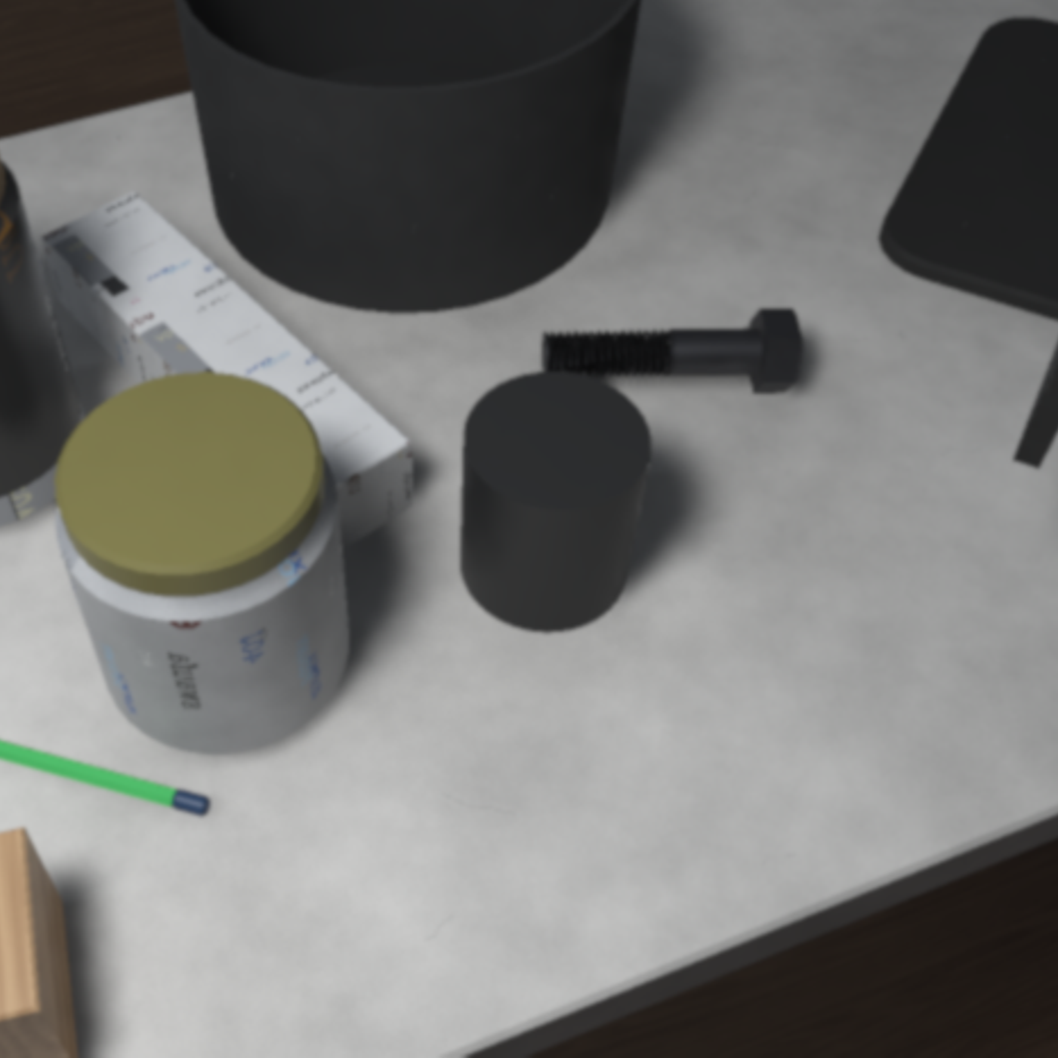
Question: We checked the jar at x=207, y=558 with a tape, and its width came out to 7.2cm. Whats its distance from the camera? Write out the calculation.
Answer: True size = 7.2 cm (as stated)
Edge pixels: (80, 605), (338, 519)
Apparent size = sqrt((338 - 80)^2 + (605 - 519)^2) = 272 px
Focal length ≈ 1370 px
Distance = focal length * true size / apparent size = 1370 * 7.2 / 272 = 36.3 cm
